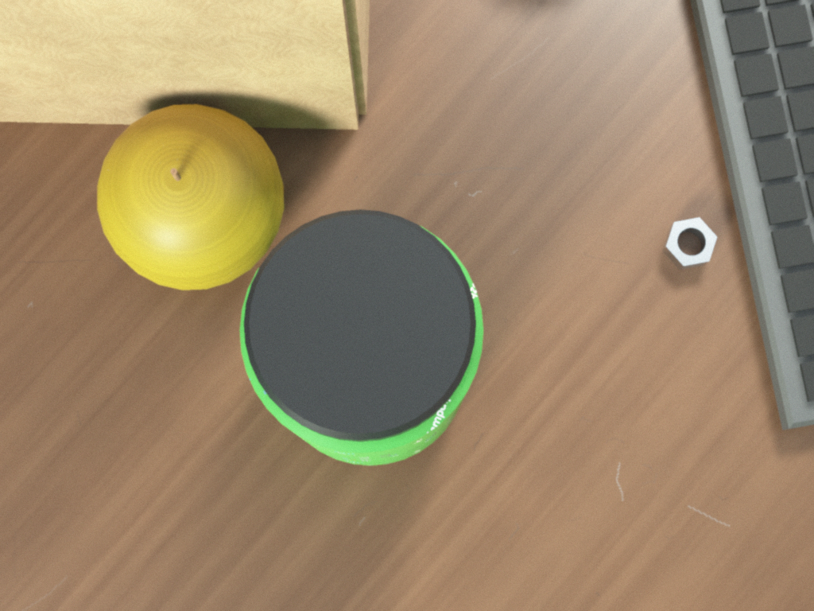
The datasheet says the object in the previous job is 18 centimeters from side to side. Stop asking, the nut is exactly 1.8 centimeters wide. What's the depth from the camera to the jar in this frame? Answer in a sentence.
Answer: That's 39 centimeters.
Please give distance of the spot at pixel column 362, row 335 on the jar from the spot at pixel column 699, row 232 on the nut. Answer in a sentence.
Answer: It comes to 17.6 centimeters.
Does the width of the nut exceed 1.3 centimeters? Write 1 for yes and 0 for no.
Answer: 1
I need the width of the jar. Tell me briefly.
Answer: 6.8 centimeters
